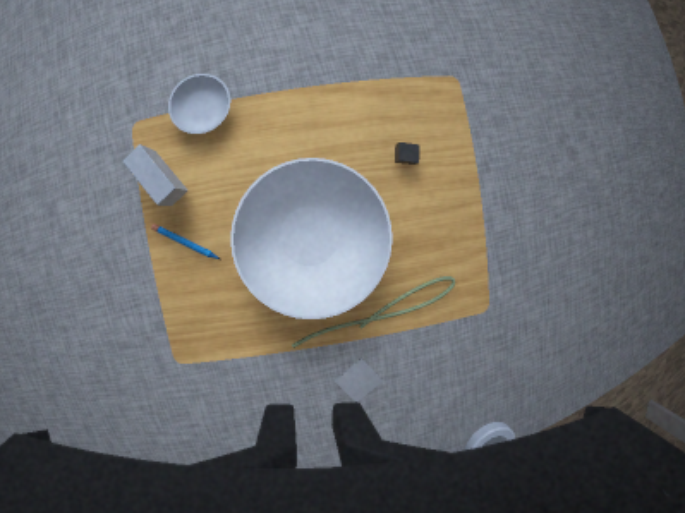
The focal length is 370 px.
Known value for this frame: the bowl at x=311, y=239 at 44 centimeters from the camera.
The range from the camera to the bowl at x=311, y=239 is 44 centimeters.
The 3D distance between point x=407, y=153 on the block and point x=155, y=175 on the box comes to 30 centimeters.
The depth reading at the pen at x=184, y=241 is 41 centimeters.
